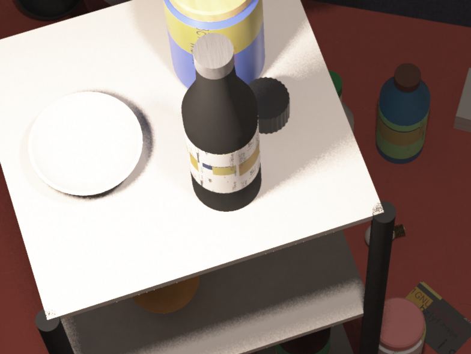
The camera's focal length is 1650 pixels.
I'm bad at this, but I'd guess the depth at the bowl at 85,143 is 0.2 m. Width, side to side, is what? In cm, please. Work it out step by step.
Distance from the camera ≈ 141.0 cm
Endpoints: (28, 143), (142, 143)
Size in pixels = 142 - 28 = 114 px
True size = distance from the camera * size in pixels / focal length = 141.0 * 114 / 1650 = 9.7 cm
